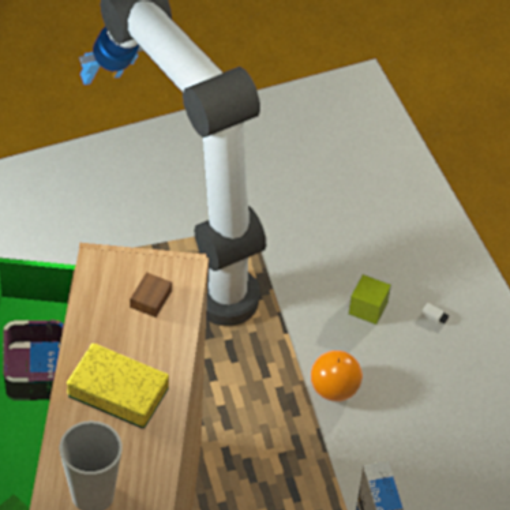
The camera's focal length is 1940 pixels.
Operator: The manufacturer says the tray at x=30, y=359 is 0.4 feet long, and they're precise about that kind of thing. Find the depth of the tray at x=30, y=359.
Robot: 9.5 feet.
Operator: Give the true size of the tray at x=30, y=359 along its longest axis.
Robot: 0.4 feet.
